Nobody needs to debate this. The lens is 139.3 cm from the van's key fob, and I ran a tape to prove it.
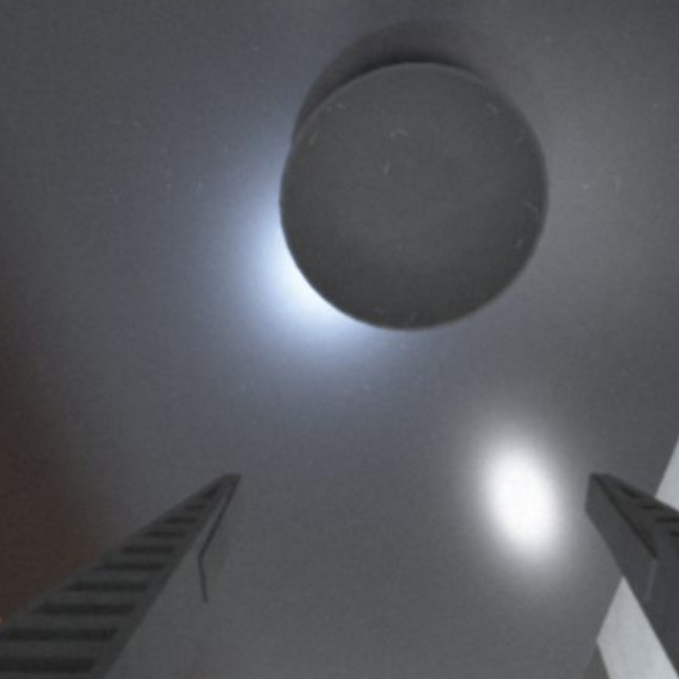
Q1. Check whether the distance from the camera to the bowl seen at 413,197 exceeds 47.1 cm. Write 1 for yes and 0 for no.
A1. 0

